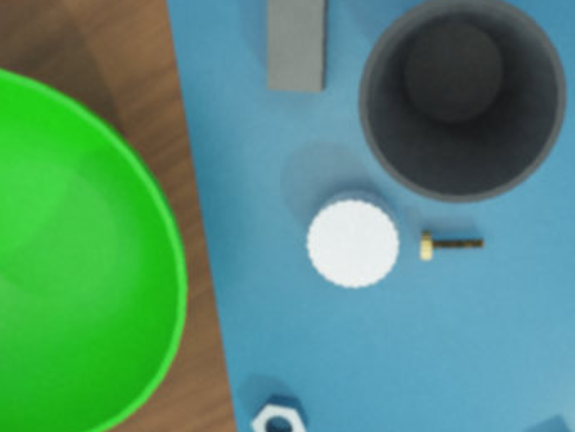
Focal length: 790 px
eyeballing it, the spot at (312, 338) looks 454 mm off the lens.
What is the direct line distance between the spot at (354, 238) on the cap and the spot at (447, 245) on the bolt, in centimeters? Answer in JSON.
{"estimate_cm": 4.7}
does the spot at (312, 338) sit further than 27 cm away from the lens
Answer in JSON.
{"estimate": true}
